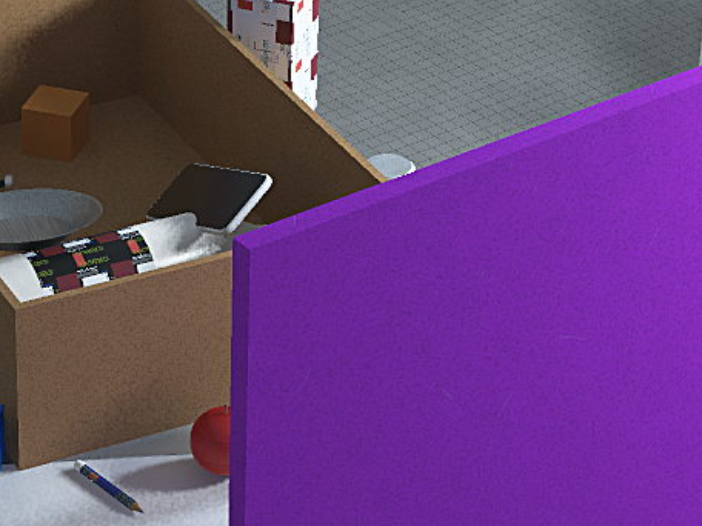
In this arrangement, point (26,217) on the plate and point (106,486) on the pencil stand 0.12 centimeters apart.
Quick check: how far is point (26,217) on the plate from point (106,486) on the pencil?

0.12 centimeters can't be right. It looks like about 36 centimeters.

